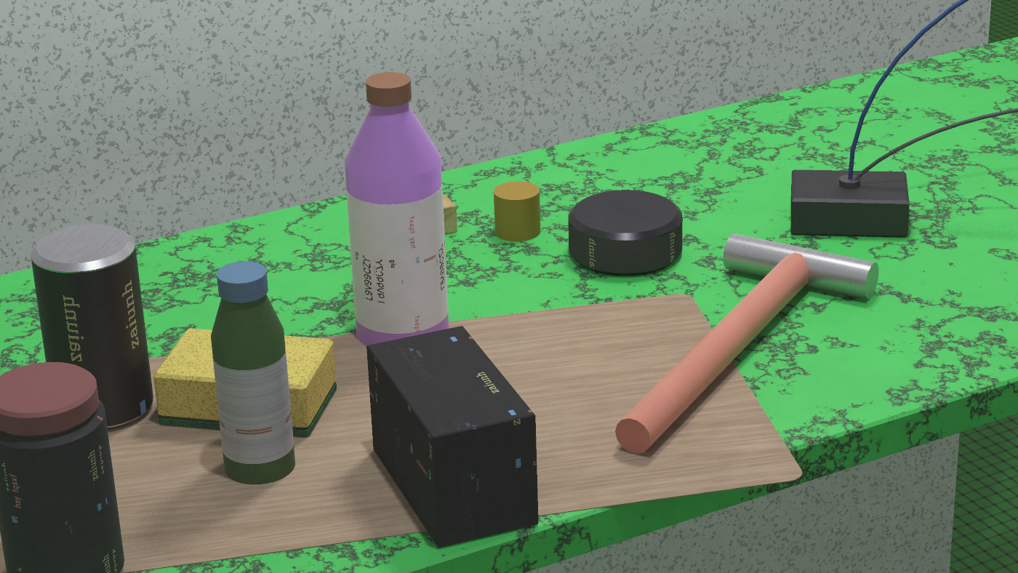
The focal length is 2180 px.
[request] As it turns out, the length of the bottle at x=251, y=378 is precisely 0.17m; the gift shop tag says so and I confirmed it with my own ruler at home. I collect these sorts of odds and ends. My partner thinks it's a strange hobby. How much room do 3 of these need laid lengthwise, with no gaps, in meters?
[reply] 0.51m
